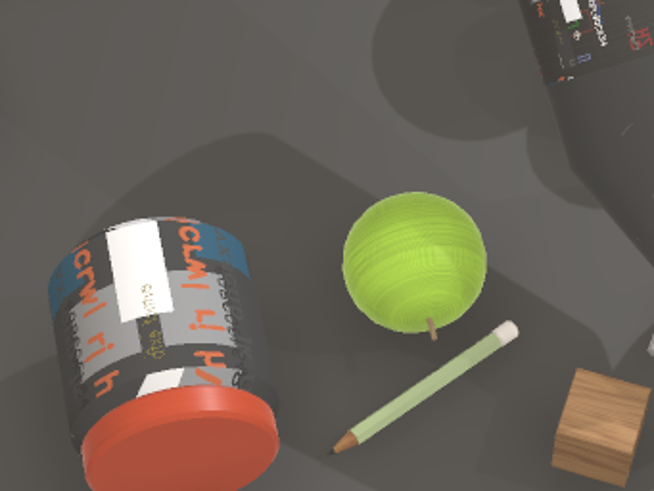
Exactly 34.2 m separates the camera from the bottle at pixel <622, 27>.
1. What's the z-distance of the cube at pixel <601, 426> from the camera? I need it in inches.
about 36.2 inches
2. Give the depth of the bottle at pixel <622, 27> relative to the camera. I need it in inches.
It looks closer to 34.2 inches, so I'd double-check that 34.2 m.
